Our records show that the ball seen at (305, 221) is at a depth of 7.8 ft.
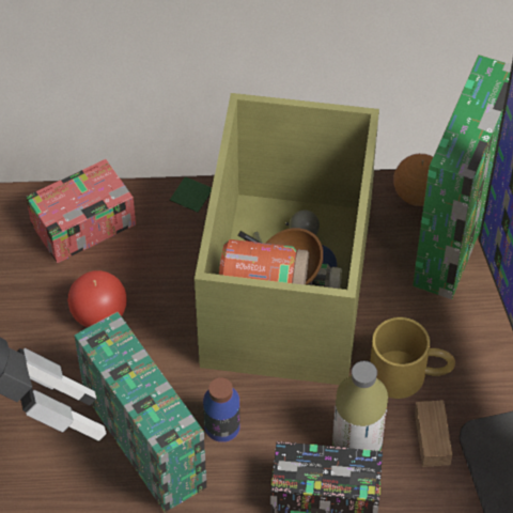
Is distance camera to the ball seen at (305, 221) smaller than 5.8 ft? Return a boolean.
False
